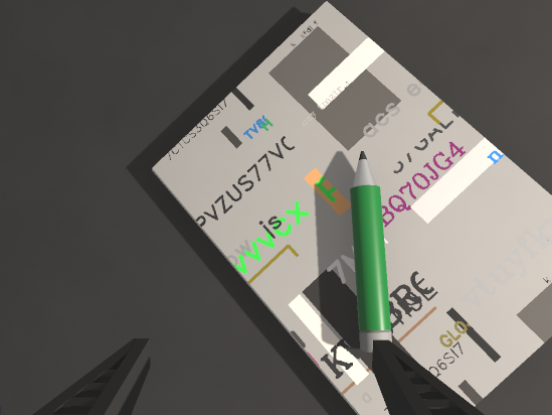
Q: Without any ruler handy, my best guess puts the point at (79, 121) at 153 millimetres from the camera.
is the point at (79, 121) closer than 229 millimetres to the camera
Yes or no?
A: No
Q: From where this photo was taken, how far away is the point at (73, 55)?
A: 343 millimetres
